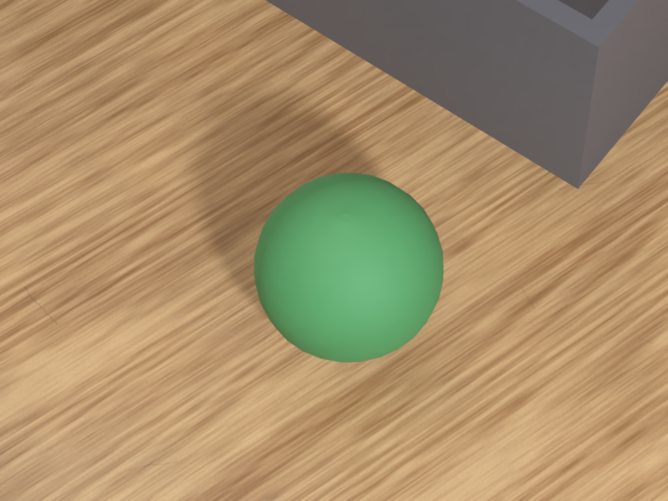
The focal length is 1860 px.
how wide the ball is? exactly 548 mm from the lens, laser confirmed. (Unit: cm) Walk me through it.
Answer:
Distance from the camera ≈ 54.8 cm, as given
Edge pixels: (254, 267), (443, 267)
Apparent size = 443 − 254 = 189 px
Real size = distance from the camera × apparent size ÷ focal length = 54.8 × 189 ÷ 1860 = 5.6 cm
